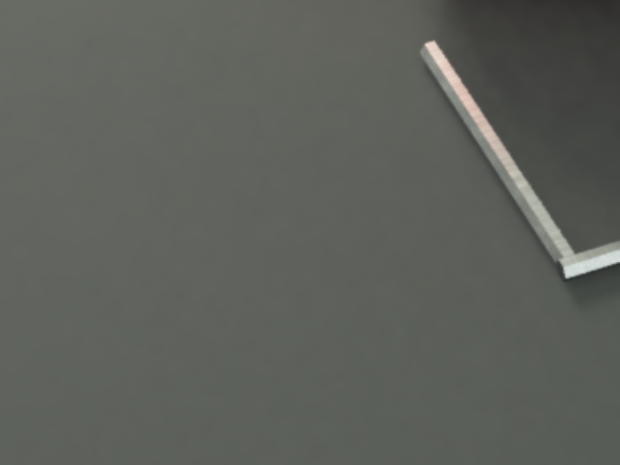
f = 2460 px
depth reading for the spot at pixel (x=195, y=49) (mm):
513
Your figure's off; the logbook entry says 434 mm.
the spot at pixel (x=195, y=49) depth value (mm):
434
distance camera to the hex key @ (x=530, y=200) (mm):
396
